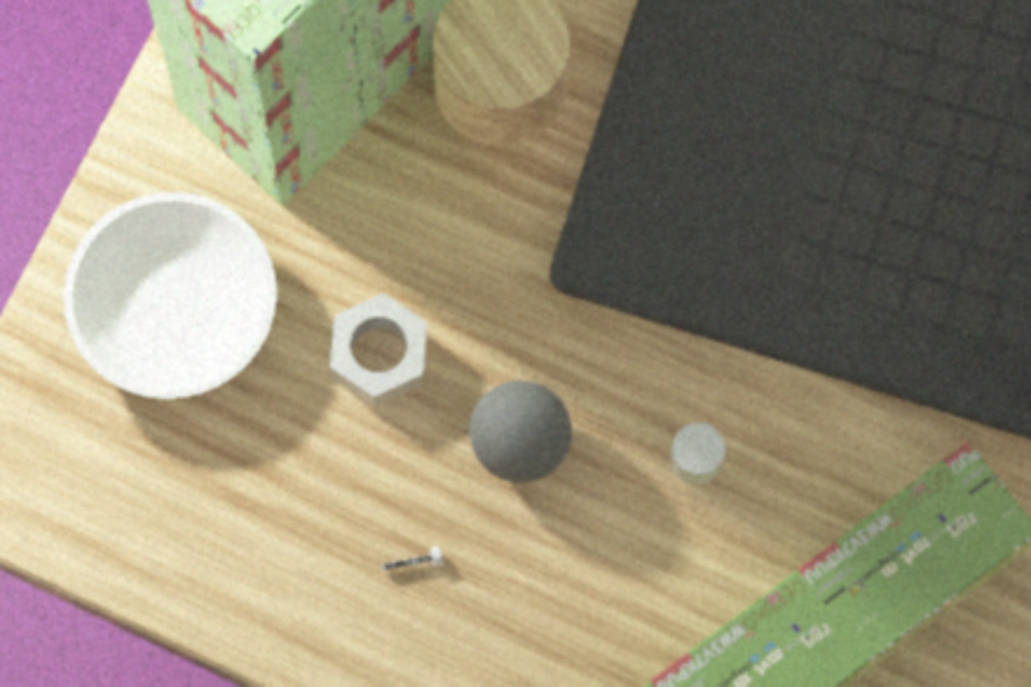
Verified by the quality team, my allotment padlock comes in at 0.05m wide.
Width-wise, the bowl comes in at 0.09m.
